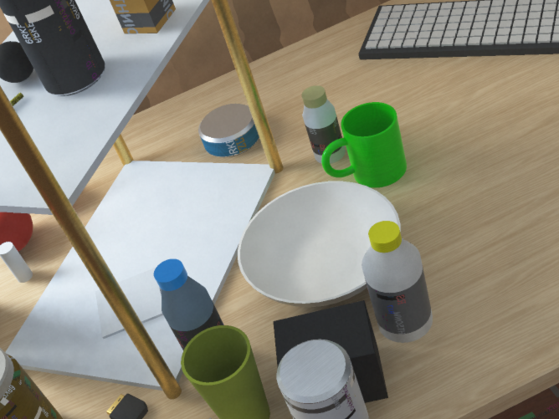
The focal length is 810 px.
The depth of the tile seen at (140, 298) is 970 mm.
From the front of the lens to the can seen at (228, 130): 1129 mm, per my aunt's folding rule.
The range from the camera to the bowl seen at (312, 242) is 976 mm.
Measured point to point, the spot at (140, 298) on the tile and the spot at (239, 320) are 132 mm apart.
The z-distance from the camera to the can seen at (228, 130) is 1129 mm.
